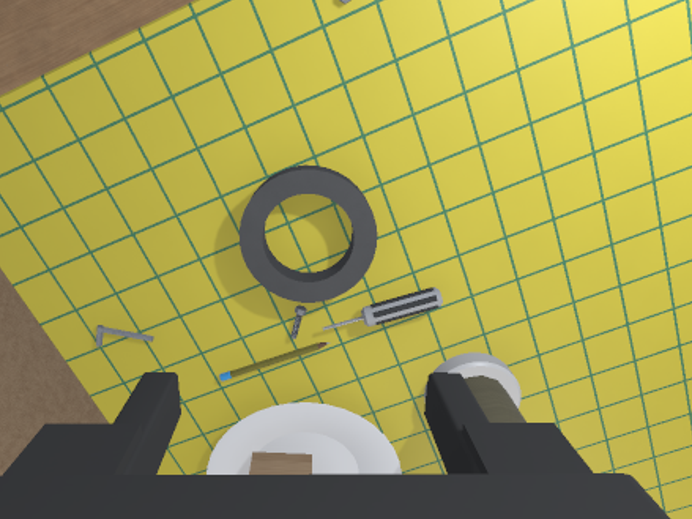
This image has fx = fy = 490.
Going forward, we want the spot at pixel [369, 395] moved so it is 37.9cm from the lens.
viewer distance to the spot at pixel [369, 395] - 48.4cm
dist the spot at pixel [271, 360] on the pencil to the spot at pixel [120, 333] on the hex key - 14.3cm
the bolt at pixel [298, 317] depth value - 44.3cm
